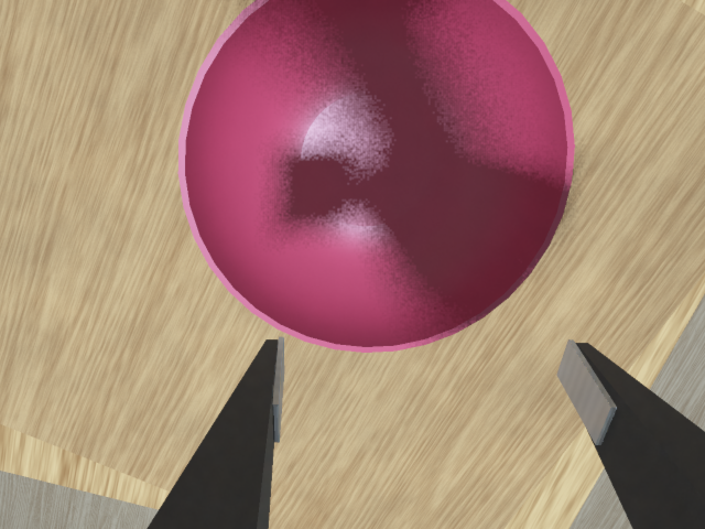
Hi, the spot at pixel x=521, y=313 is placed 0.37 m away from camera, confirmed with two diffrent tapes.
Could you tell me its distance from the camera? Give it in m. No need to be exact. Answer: 0.37
